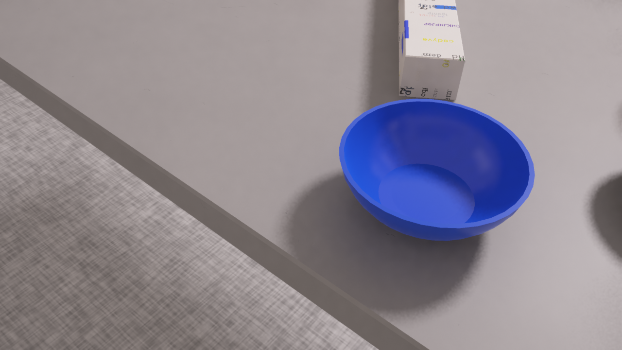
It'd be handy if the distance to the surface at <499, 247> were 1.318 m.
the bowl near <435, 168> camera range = 0.383 m
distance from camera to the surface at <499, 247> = 0.339 m
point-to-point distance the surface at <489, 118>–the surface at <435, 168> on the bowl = 0.048 m
